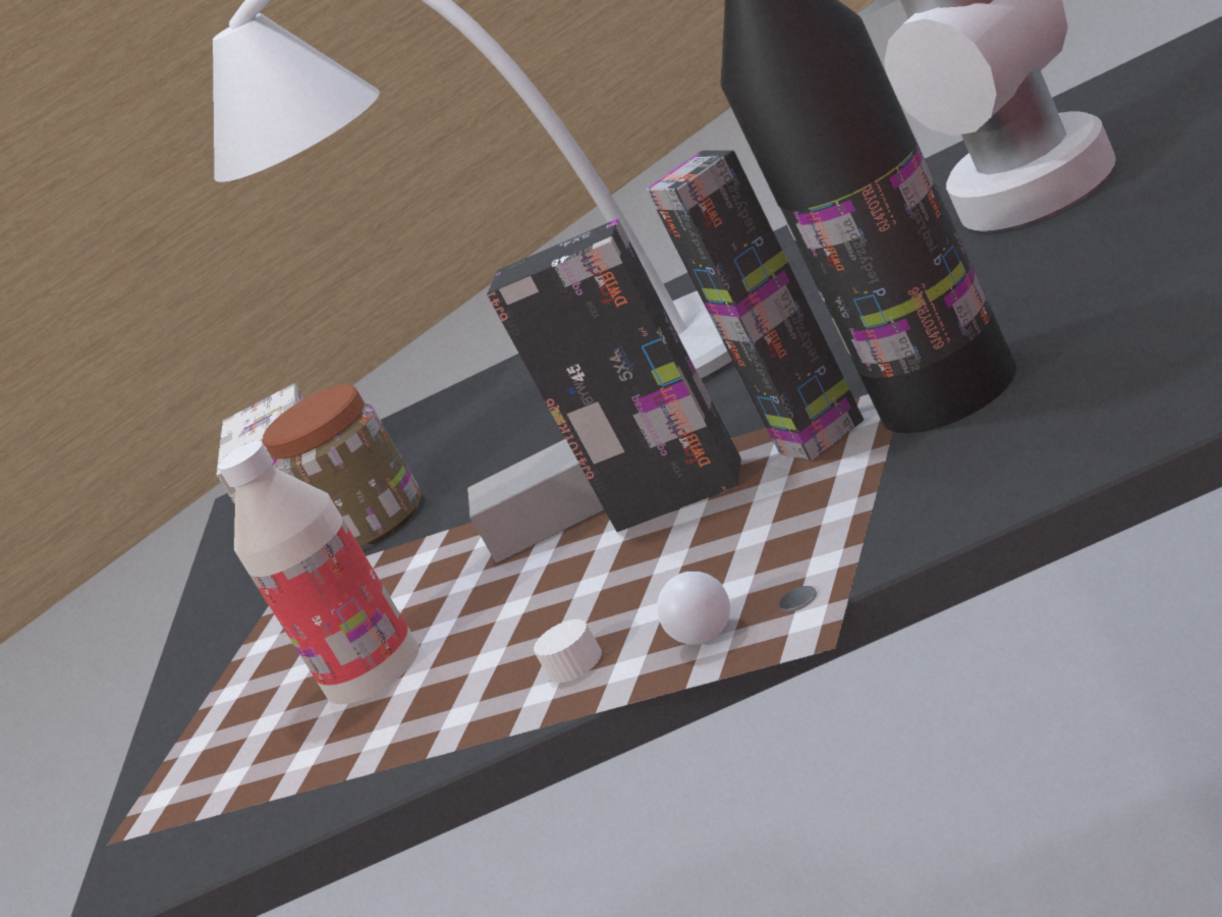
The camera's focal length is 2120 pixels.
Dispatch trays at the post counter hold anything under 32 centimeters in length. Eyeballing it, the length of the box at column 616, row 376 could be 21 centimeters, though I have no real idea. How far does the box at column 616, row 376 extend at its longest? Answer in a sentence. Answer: The overall length of the box at column 616, row 376 works out to 18.3 centimeters.
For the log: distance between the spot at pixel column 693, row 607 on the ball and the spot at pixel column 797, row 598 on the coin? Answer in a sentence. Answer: The Euclidean distance from the spot at pixel column 693, row 607 on the ball to the spot at pixel column 797, row 598 on the coin measures 5.8 centimeters.
